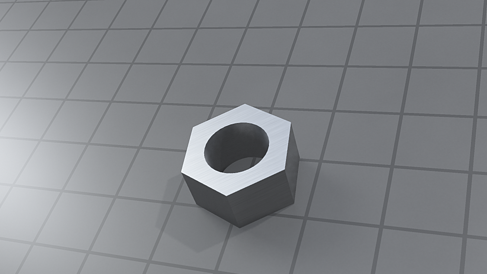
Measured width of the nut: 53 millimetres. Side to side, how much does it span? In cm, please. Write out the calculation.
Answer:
Real span ≈ 5.3 cm, as given
Answer: 5.3 cm
